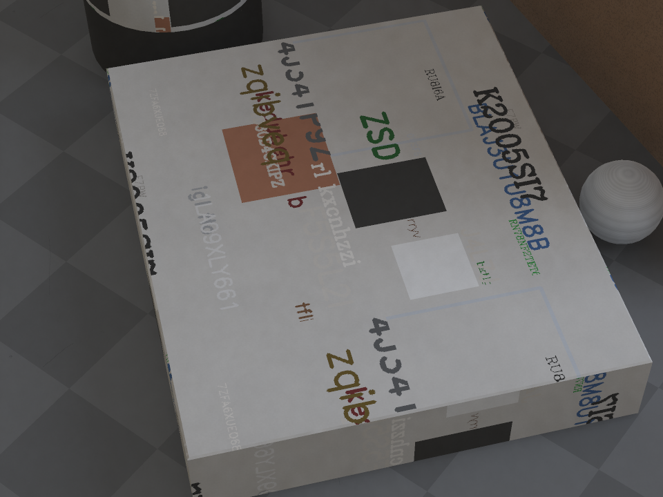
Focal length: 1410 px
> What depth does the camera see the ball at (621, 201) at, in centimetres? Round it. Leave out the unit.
60
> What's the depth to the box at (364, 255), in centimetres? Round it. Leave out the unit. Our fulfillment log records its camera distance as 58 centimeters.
58
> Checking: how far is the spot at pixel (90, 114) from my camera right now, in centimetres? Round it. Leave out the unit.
69
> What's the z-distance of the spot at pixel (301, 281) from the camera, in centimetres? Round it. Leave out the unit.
57
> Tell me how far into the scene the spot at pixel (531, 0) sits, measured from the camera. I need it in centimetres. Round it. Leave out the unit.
72
